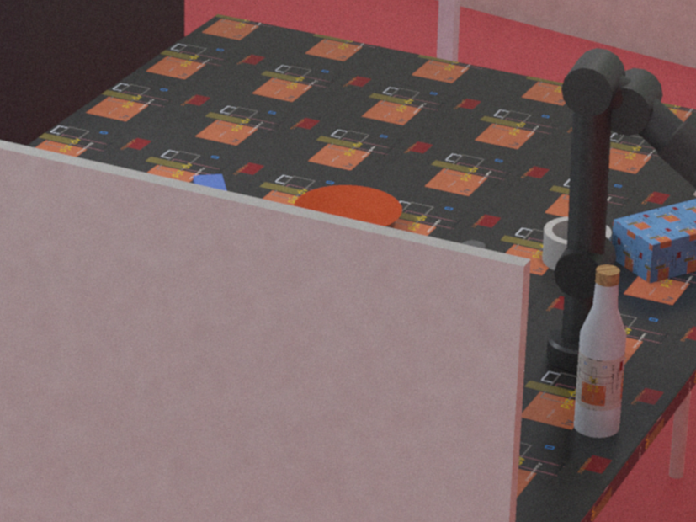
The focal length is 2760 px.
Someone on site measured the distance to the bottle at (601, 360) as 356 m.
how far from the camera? It looks closer to 356 cm, so I'd double-check that 356 m.
